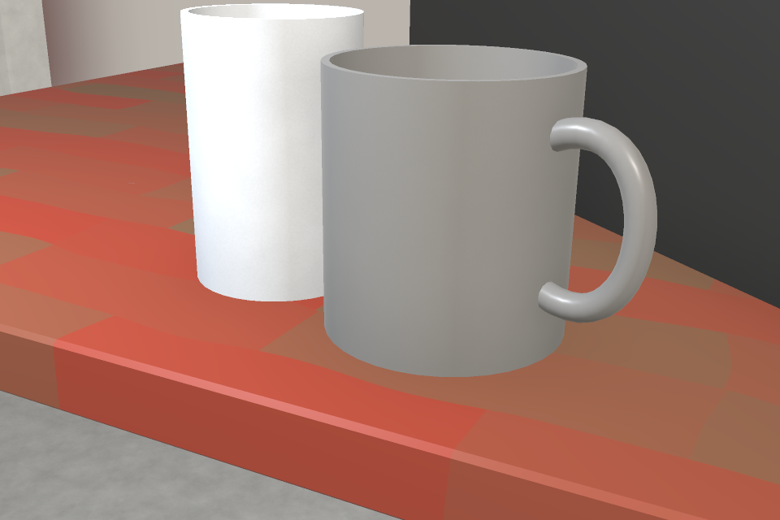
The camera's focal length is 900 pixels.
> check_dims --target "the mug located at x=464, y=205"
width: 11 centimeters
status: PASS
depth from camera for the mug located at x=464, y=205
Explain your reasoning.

Physical size = 11.0 cm (your figure)
Edge pixels: (322, 212), (657, 207)
Size in pixels = √((657 − 322)² + (212 − 207)²) = 335 px
Depth = focal length × physical size / size in pixels = 900 × 11.0 / 335 = 29.6 cm
